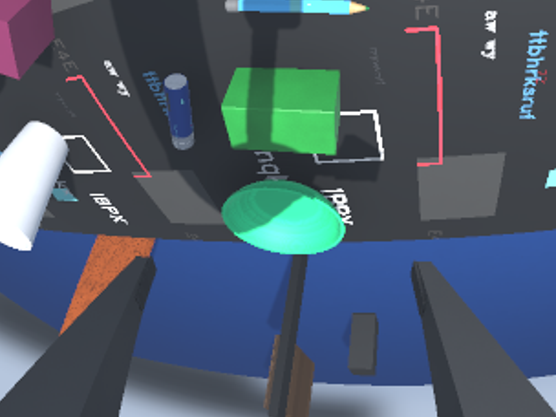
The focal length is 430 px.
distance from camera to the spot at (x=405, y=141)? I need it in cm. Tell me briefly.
The depth is 31.7 cm.

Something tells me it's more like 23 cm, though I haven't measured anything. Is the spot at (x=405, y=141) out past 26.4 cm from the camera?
Yes

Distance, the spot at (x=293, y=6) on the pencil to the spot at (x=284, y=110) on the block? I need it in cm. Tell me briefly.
Around 6.3 cm, point to point.

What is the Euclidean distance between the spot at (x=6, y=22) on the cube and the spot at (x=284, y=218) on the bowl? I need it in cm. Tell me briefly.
30.1 cm

